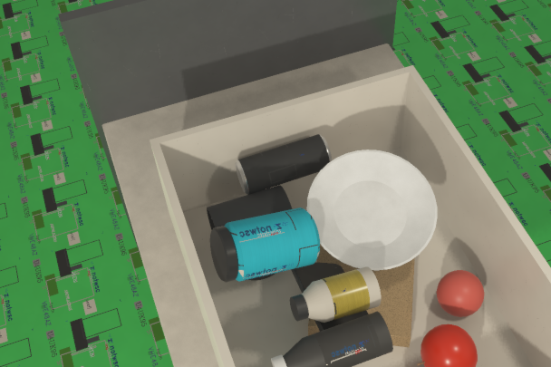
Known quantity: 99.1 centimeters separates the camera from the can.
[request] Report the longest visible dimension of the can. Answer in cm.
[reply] 12.5cm end to end.
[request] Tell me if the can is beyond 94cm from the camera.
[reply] yes
